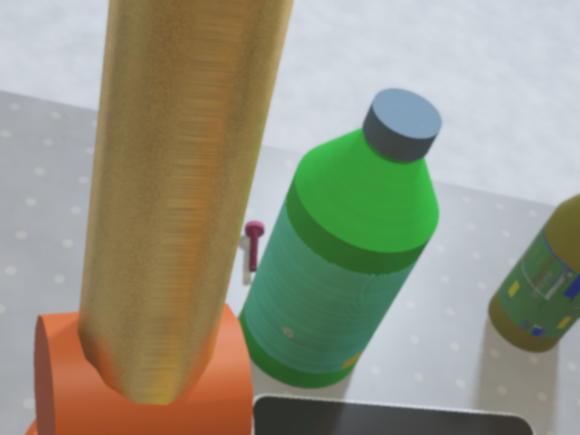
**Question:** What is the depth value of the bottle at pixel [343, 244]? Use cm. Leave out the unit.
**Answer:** 36.3

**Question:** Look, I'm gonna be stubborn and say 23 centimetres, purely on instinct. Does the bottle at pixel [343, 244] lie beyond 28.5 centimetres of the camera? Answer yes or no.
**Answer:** Yes.

